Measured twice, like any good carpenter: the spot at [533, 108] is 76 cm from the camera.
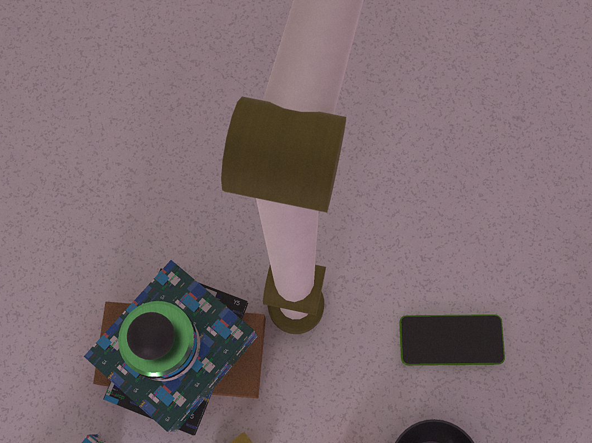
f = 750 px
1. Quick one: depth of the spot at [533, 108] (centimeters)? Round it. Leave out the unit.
76
